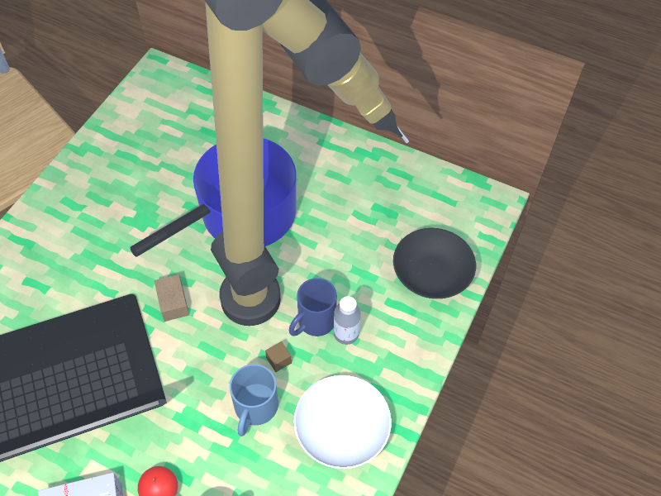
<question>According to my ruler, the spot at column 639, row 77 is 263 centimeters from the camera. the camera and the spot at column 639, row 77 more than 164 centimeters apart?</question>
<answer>Yes.</answer>
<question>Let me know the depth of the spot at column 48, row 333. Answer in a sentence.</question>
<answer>The range from the camera to the spot at column 48, row 333 is 137 centimeters.</answer>
